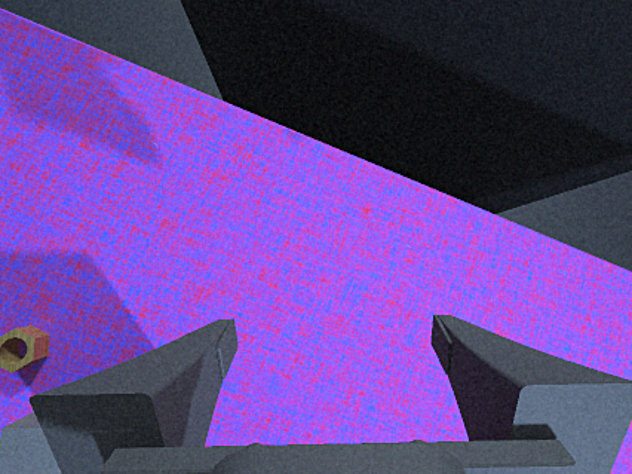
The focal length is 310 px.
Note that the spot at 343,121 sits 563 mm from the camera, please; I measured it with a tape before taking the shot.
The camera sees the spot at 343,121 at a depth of 563 mm.
